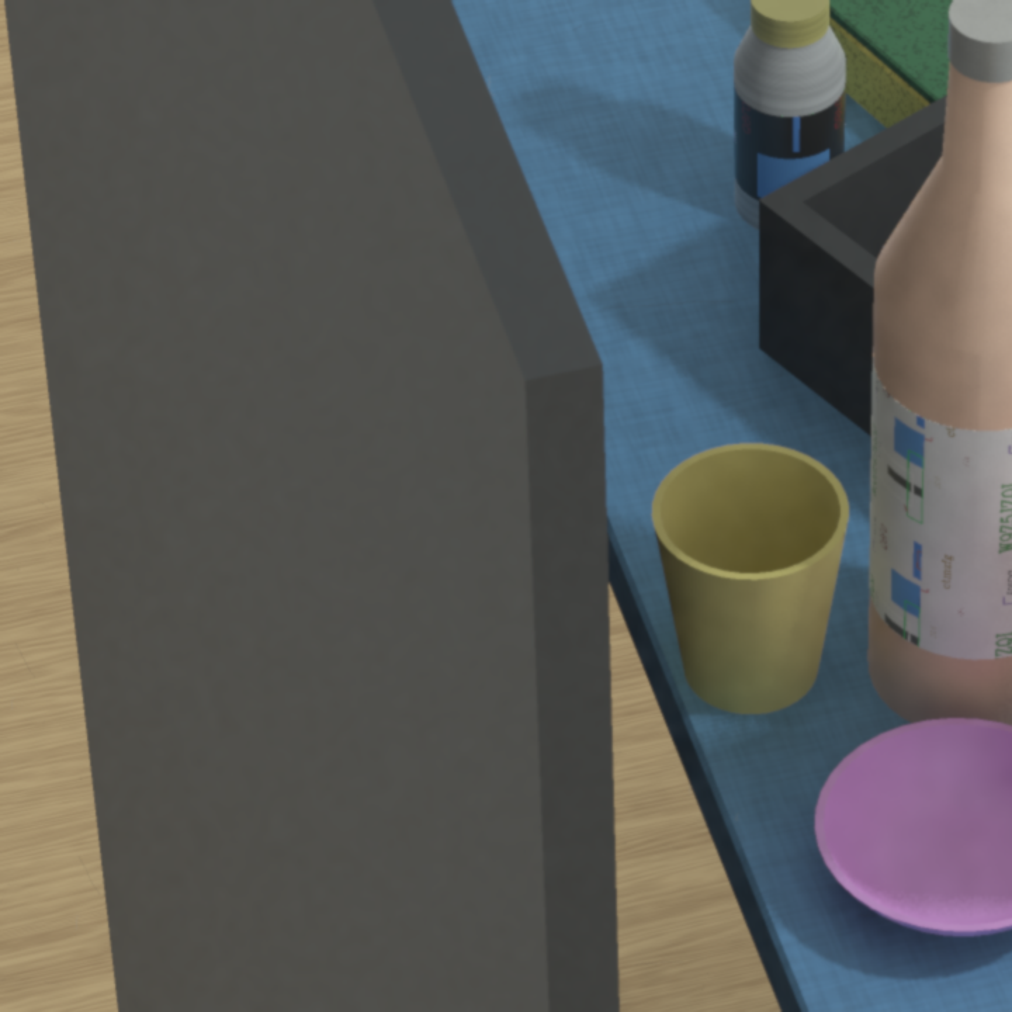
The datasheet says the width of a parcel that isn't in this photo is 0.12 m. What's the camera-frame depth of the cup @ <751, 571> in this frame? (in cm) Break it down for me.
True span ~ 6.3 cm
Opposite edges: (667, 594), (840, 560)
Span in pixels = sqrt((840 - 667)**2 + (594 - 560)**2) = 176 px
Focal length ~ 5990 px
Distance from the camera = focal length * true span / span in pixels = 5990 * 6.3 / 176 = 214.4 cm
